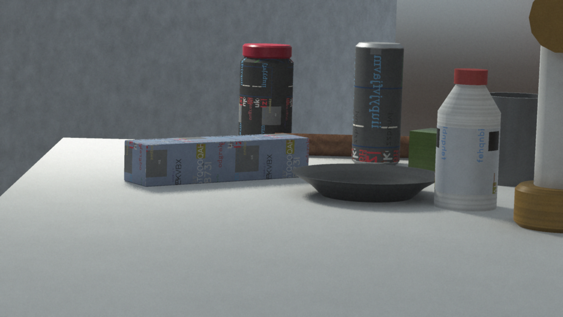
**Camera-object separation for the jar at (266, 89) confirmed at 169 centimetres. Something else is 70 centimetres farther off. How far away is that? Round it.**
239 centimetres.

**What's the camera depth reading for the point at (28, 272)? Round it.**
98 centimetres.

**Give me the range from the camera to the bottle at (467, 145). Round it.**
129 centimetres.

